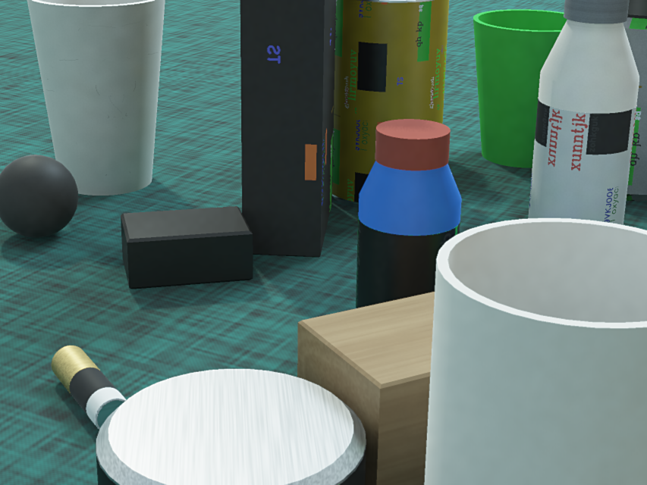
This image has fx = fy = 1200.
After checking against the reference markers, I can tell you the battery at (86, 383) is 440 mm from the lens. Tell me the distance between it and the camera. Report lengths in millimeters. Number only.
440
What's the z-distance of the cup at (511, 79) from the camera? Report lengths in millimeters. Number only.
714
